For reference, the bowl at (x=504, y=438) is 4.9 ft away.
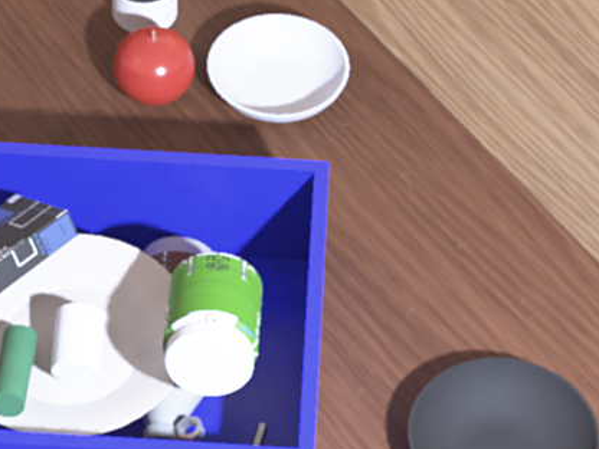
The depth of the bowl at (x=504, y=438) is 4.9 ft.
